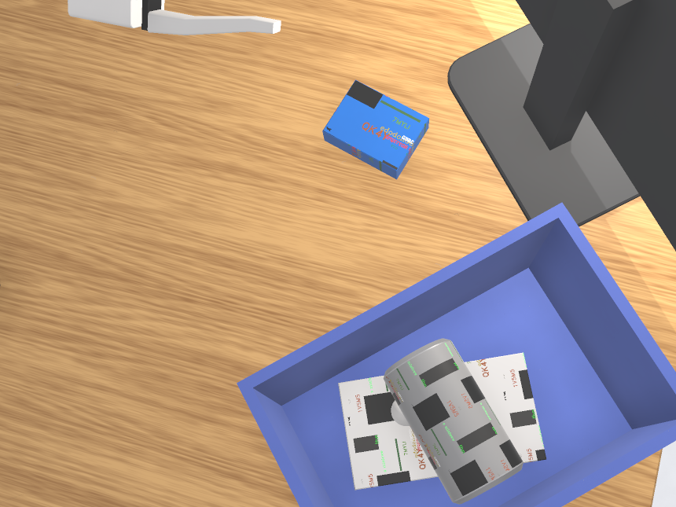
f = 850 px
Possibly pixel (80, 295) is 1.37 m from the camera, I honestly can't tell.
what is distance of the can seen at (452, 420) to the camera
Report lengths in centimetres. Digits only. 67.1
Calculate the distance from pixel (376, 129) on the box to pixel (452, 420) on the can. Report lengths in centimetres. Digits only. 33.2
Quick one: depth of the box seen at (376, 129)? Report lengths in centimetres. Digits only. 87
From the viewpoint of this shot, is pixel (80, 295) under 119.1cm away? Yes.
